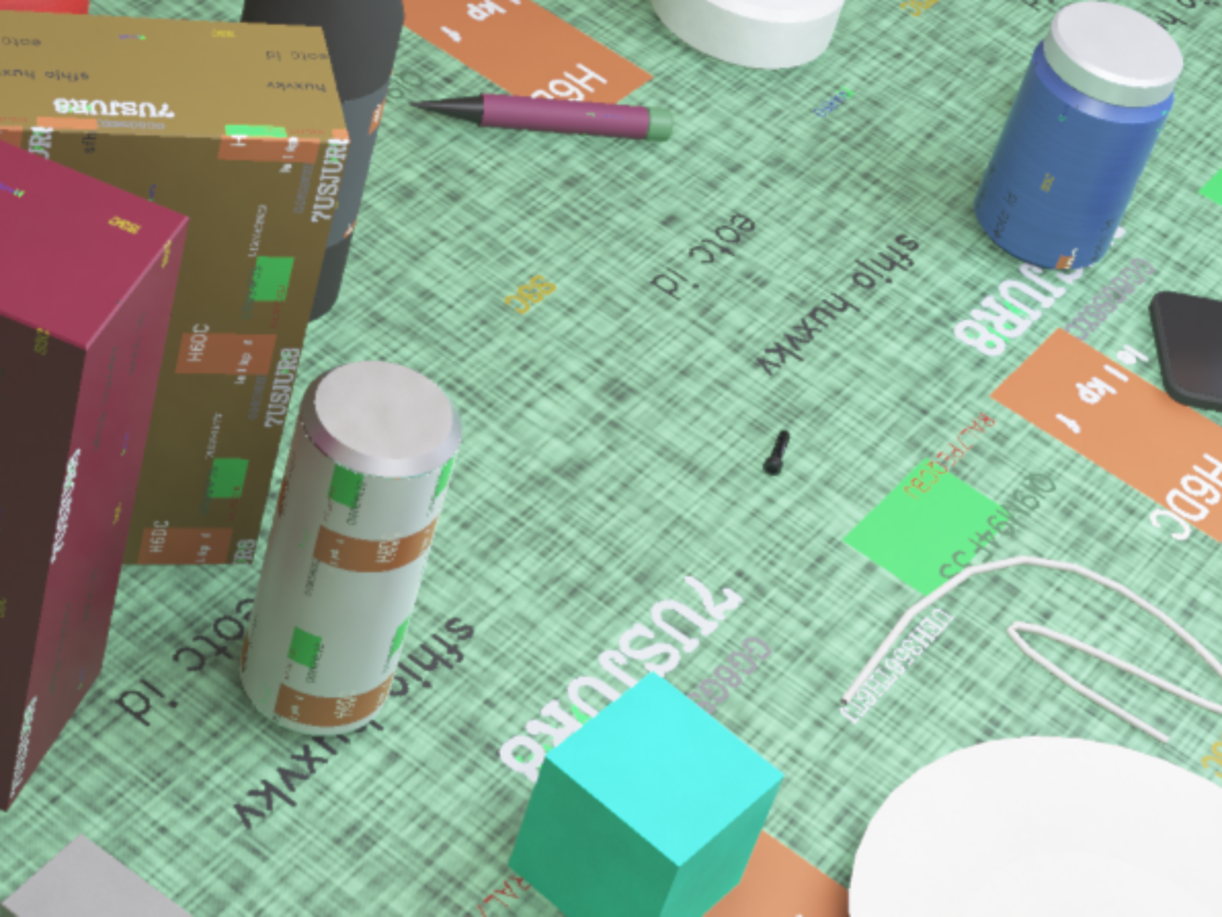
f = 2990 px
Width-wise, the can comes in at 5.2 cm.
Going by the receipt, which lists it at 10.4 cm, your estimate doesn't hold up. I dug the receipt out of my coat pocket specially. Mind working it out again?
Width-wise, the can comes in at 10.4 cm.
